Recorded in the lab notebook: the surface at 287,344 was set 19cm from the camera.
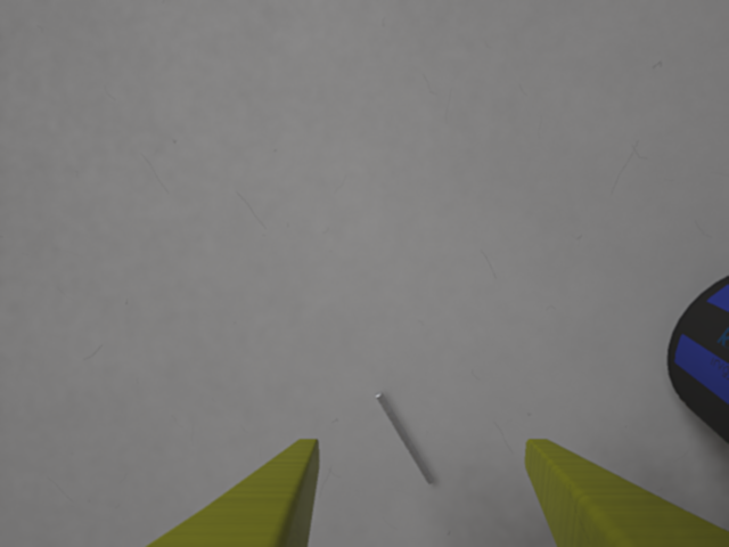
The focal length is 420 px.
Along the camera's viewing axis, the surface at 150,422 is 21cm out.
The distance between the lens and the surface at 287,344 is 19cm.
